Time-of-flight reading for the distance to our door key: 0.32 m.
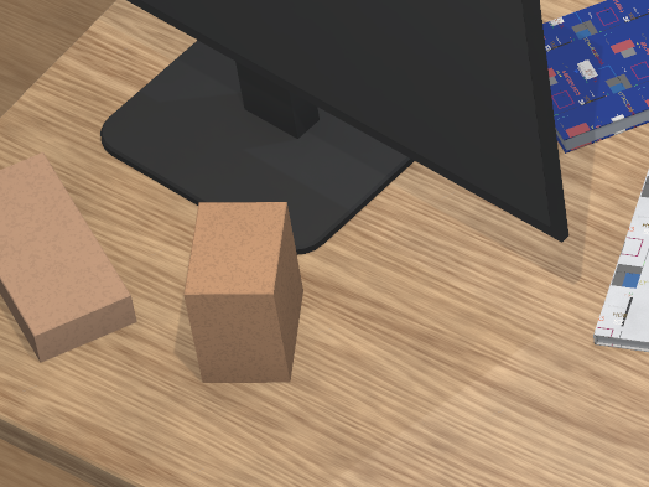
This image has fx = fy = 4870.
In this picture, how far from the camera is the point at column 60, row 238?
3.62 m
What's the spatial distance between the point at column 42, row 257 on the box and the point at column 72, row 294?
0.05 m
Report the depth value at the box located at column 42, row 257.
3.61 m
